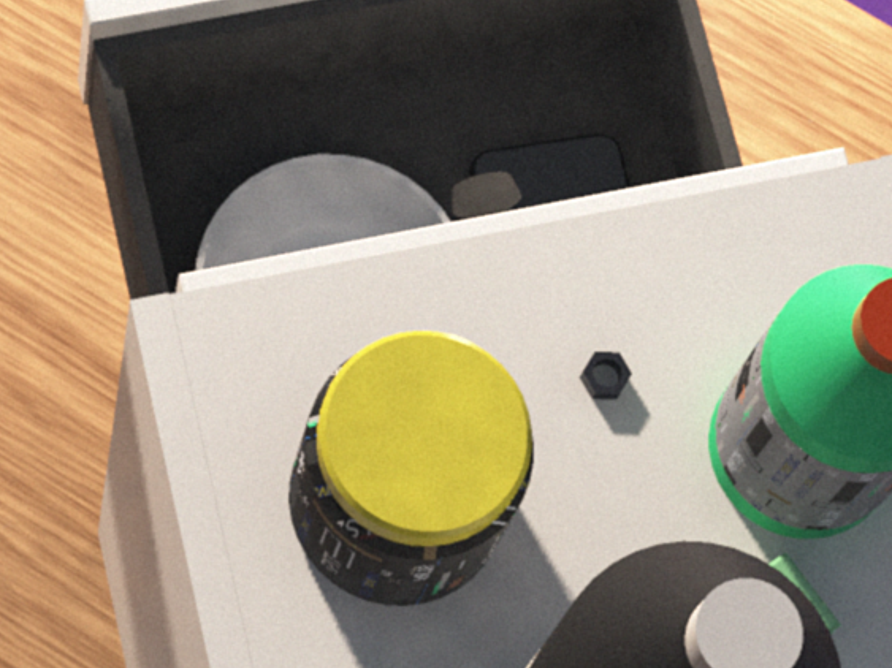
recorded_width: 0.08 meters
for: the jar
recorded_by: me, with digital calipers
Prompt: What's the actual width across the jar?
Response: 0.08 meters, going by the figure you gave.

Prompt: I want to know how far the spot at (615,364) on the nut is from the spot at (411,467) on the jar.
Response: Straight line: 0.15 meters.

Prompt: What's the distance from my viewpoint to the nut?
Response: Depth: 1.45 meters.

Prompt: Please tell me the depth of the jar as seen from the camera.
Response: 1.32 meters.

